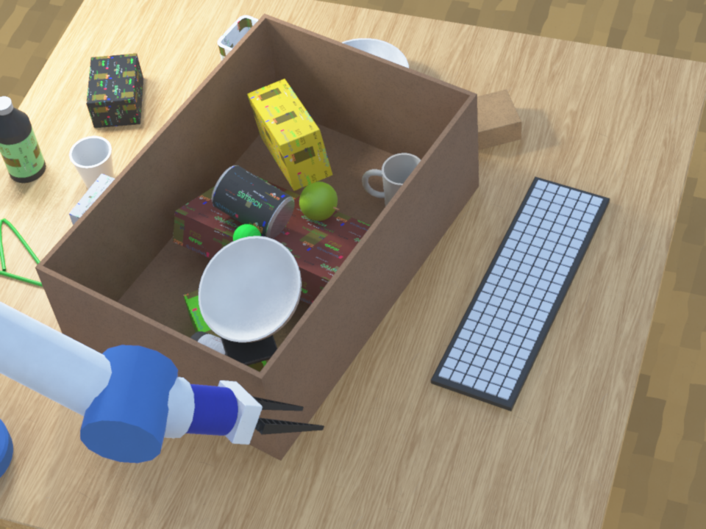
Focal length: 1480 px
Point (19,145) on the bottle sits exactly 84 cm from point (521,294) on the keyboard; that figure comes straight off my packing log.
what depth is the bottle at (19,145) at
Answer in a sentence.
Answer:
The camera is 238 cm from the bottle at (19,145).
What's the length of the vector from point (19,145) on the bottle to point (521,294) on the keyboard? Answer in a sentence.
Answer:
I get 84 cm.
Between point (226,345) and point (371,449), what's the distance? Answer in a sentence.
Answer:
It comes to 25 cm.
